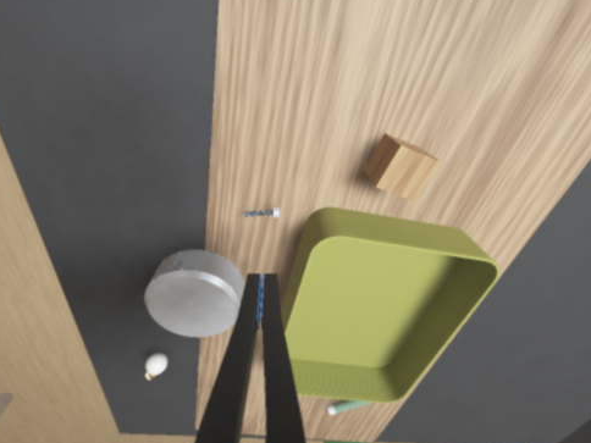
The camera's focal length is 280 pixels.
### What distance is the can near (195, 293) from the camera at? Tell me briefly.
Around 23.4 cm.

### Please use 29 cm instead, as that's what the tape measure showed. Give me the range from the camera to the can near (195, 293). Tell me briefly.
29 cm from the camera.

